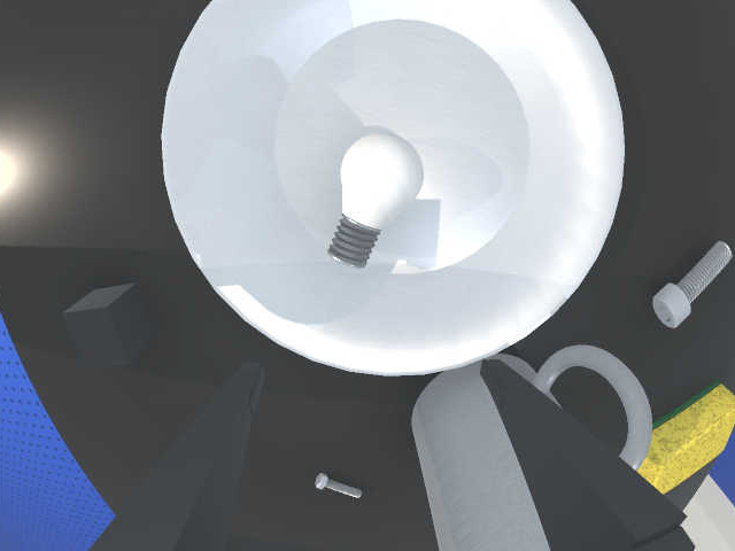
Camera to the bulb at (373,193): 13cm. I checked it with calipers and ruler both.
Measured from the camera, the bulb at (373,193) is 13cm away.
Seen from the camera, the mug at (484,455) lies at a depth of 13.8cm.
